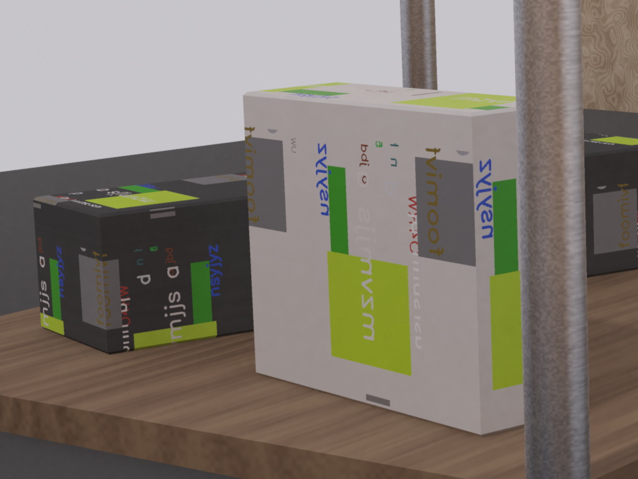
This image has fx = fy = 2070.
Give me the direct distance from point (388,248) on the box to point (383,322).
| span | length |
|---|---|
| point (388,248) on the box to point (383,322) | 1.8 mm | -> About 1.8 cm, going by the photo. Is 1.8 mm a typo?
